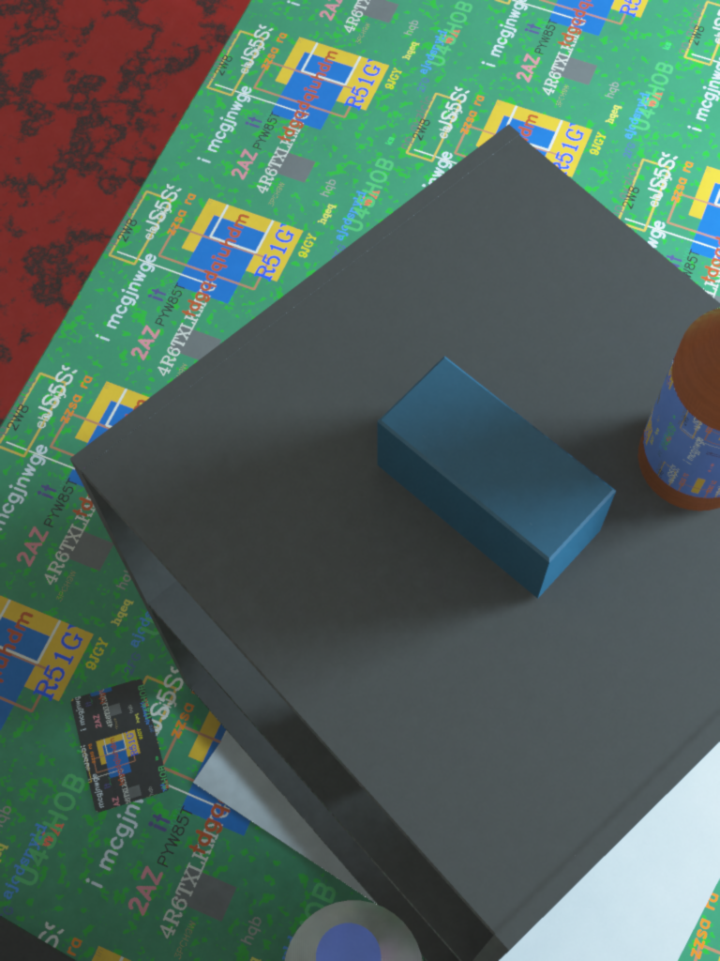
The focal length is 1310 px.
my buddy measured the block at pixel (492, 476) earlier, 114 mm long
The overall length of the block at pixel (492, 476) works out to 114 mm.
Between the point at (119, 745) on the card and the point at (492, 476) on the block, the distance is 548 mm.
